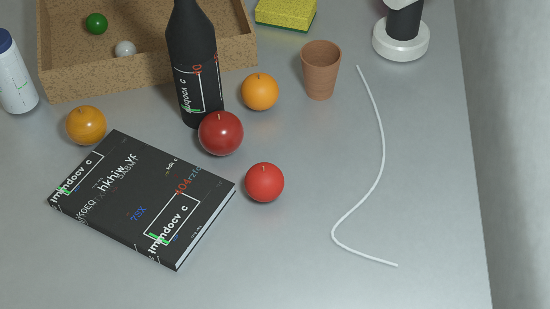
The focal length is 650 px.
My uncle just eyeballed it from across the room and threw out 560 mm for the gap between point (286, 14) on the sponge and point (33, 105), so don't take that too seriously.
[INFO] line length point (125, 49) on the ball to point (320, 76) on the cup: 370 mm
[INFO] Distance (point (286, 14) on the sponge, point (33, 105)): 493 mm
